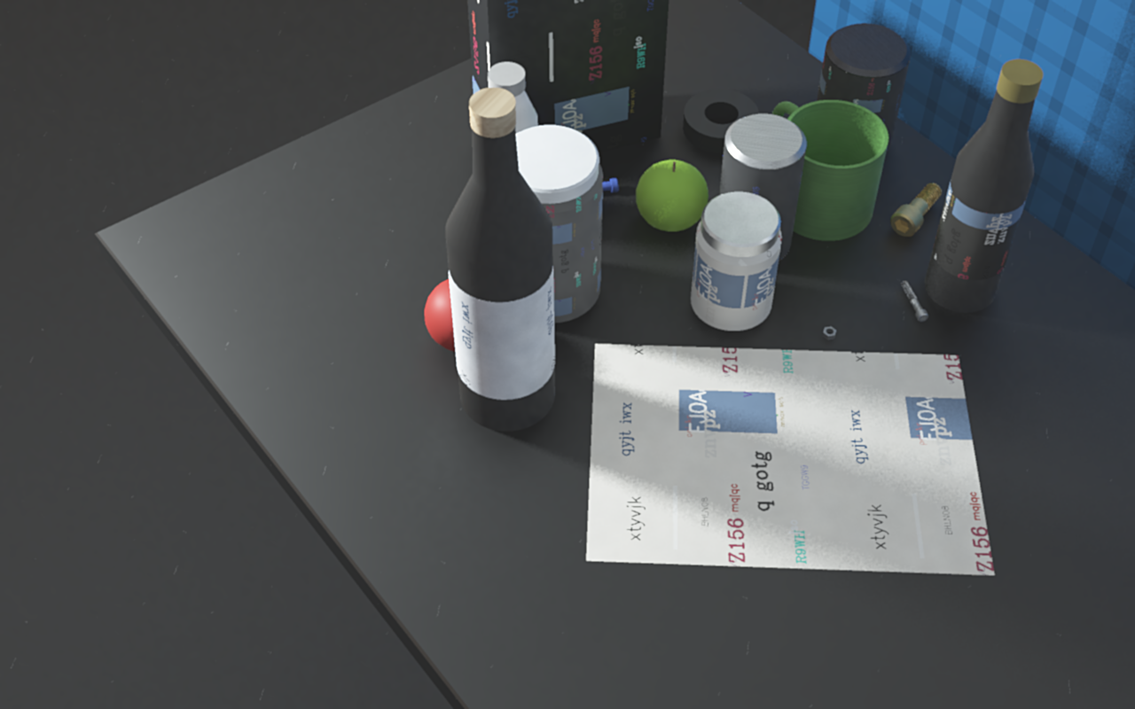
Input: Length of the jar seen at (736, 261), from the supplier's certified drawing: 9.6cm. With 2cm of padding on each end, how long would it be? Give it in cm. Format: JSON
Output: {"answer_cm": 13.6}
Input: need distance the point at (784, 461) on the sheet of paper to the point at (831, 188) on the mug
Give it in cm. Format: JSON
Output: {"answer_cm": 21.3}
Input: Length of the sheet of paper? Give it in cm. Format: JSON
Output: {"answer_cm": 24.9}
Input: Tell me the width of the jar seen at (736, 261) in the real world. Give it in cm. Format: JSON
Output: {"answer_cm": 5.5}
